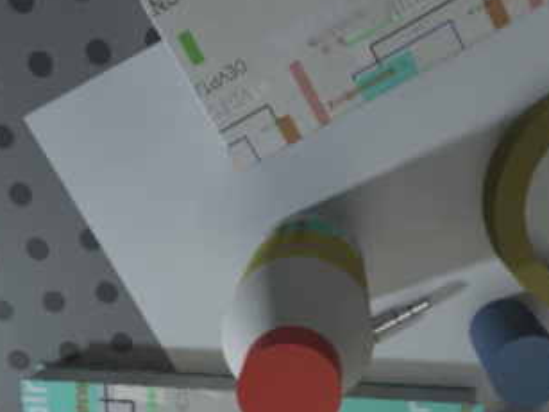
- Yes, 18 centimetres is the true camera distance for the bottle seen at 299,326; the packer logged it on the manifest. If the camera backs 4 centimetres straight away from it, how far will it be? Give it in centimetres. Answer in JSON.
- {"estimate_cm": 22}
